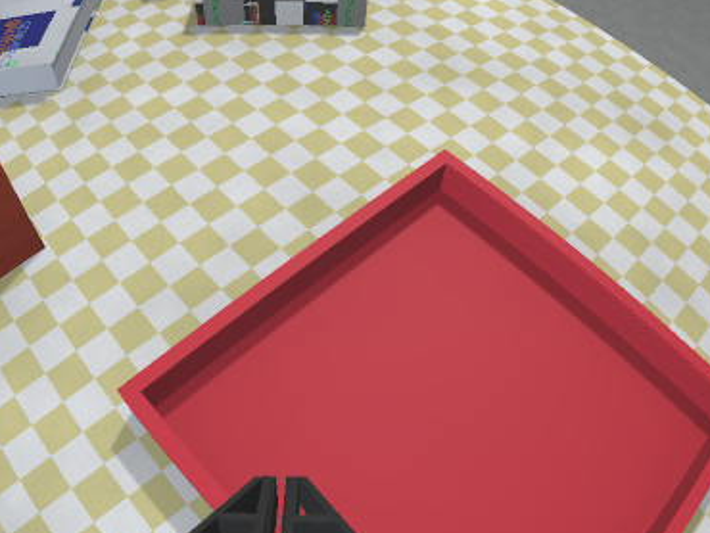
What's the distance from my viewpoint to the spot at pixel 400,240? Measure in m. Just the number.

0.23

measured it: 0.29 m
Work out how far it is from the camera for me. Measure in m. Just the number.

0.29

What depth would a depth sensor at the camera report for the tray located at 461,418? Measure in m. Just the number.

0.24

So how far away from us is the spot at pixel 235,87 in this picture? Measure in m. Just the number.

0.35

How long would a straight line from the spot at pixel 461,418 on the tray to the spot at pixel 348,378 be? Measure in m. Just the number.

0.05

